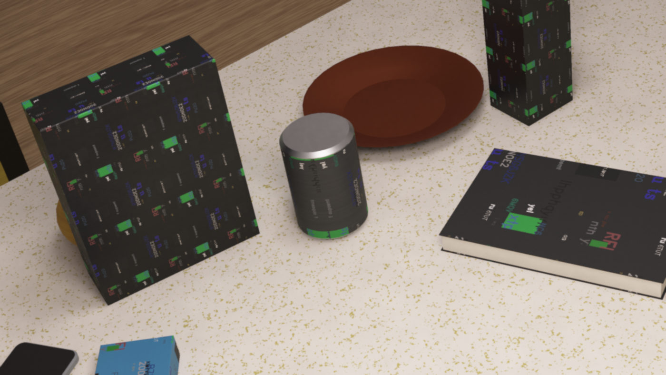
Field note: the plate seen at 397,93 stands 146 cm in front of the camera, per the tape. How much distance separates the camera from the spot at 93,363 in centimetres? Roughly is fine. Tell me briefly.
Seen from the camera, the spot at 93,363 lies at a depth of 115 cm.
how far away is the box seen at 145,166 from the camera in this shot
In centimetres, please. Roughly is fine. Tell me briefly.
In camera coordinates, the box seen at 145,166 has a depth of 116 cm.
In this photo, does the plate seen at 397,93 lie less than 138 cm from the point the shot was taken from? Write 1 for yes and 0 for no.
0
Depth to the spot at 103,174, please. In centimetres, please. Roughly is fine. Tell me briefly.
Relative to the camera, the spot at 103,174 sits at a depth of 113 cm.
